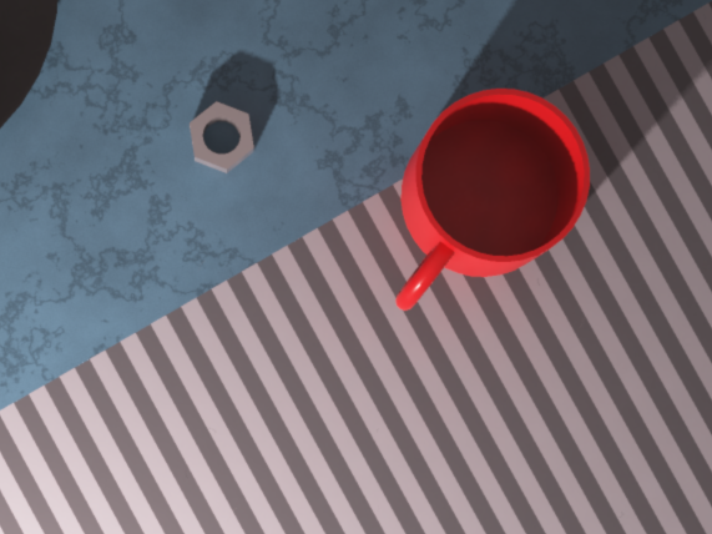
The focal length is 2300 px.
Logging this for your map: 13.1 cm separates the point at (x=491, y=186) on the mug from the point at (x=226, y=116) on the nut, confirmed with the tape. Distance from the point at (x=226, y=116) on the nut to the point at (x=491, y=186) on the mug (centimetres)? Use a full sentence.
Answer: From the point at (x=491, y=186) on the mug to the point at (x=226, y=116) on the nut it is 13.1 cm.
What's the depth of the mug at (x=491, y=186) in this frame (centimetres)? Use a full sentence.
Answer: The range from the camera to the mug at (x=491, y=186) is 110.1 cm.
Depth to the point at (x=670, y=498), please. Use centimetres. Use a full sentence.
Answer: The distance between the lens and the point at (x=670, y=498) is 109.8 cm.
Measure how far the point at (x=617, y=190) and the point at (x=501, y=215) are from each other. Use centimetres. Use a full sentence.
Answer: Going straight from the point at (x=617, y=190) to the point at (x=501, y=215) covers 5.8 cm.
